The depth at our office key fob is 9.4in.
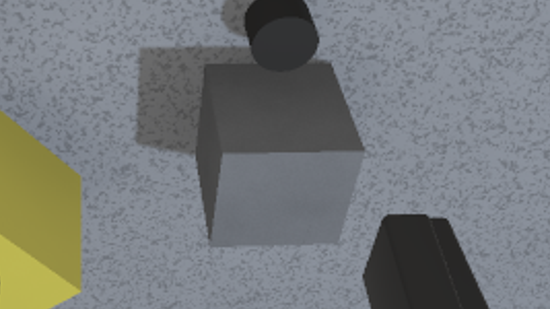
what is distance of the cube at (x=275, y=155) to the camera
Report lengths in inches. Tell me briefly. About 8.9in.
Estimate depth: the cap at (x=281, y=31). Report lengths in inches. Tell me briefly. Roughly 9in.
